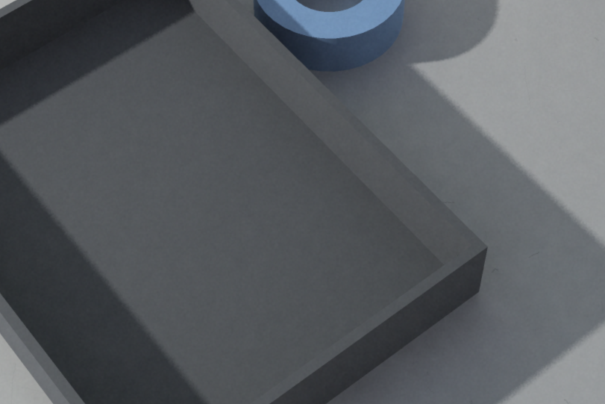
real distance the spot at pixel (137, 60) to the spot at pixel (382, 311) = 14.9 centimetres
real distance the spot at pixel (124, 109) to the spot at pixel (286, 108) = 5.9 centimetres
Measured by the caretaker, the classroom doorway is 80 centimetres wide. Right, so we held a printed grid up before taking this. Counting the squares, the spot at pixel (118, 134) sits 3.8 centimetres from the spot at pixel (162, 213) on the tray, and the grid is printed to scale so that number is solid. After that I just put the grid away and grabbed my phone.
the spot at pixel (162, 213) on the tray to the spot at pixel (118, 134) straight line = 3.8 centimetres
